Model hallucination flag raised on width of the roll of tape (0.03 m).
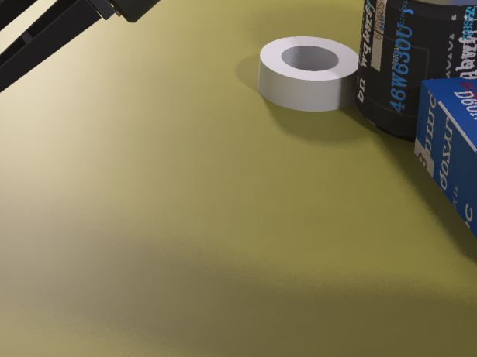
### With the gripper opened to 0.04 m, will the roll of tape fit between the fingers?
No

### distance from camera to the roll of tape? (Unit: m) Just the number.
2.29

